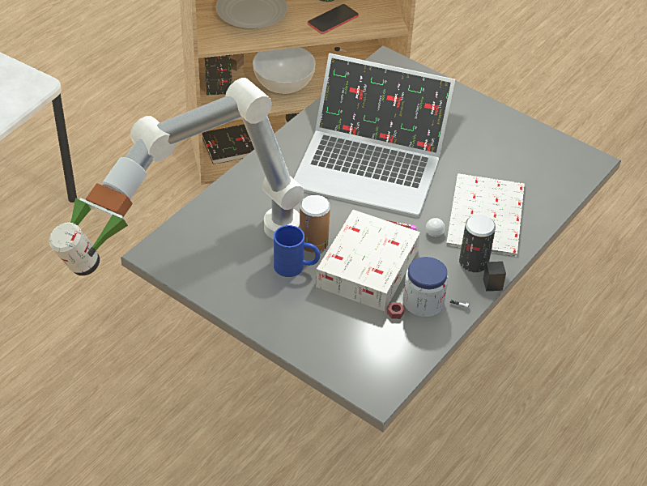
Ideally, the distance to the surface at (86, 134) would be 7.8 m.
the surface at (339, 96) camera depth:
2.9 m.
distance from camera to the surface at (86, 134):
4 m.
